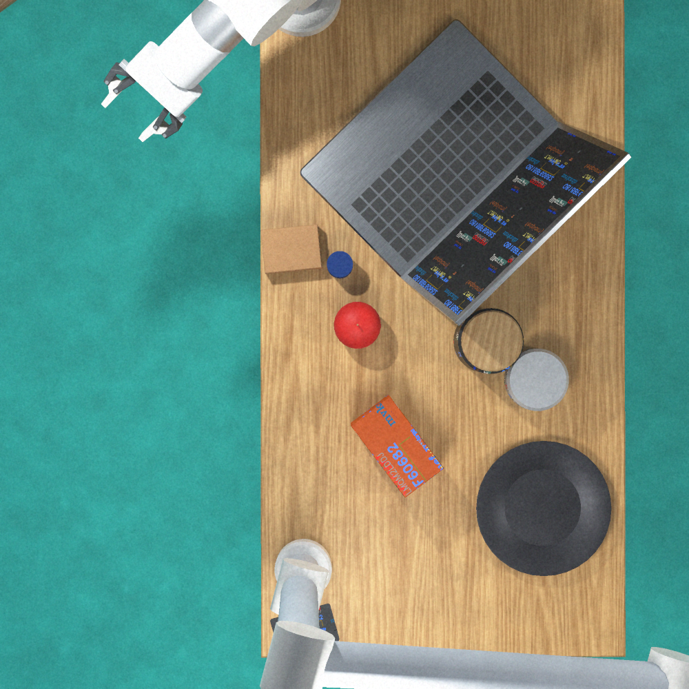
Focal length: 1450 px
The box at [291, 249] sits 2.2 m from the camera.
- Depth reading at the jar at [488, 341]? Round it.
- ~2.1 m
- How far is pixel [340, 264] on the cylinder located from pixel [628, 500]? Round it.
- ~1.3 m
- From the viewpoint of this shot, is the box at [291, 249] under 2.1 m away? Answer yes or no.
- No
